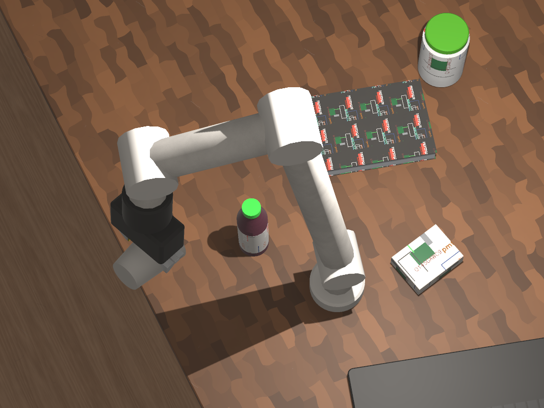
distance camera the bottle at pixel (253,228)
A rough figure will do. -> 2.4m
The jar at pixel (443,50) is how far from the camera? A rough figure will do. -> 2.5m
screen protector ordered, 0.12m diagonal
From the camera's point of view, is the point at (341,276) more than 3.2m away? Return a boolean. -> False
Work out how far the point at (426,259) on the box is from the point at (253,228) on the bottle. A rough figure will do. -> 0.3m
